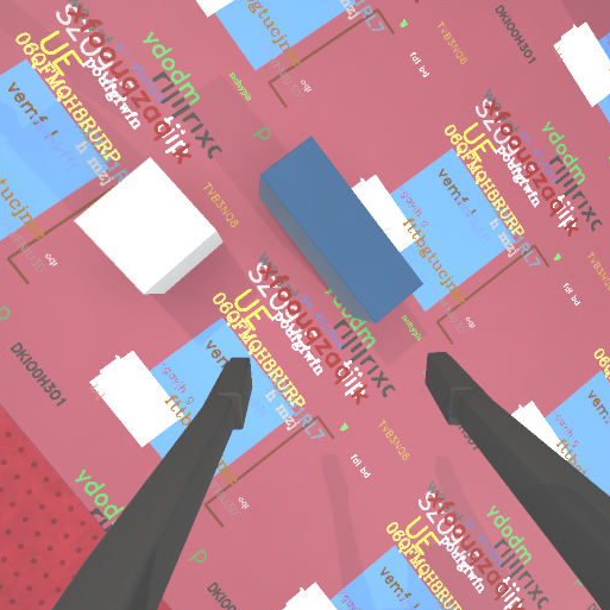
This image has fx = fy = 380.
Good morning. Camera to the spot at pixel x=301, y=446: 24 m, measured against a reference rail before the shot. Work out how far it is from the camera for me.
It looks closer to 24 centimeters, so I'd double-check that 24 m.
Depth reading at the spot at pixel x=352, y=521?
24.6 centimeters.
